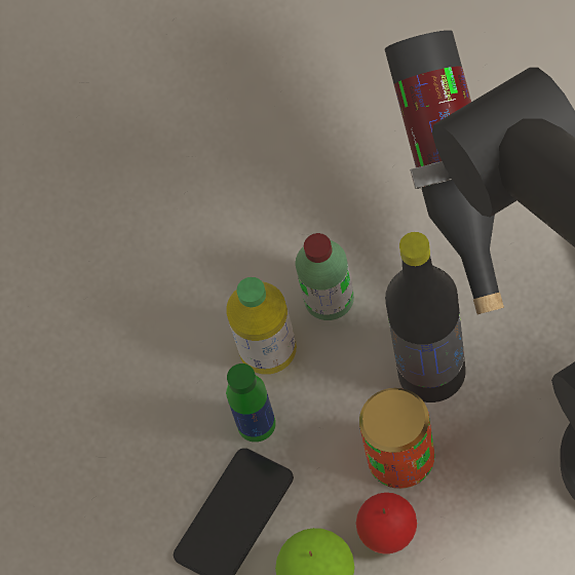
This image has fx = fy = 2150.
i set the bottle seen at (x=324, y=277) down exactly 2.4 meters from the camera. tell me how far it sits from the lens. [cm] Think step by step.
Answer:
Depth ≈ 240.0 cm (given)
No estimate is needed, so the answer is 240.0 cm.
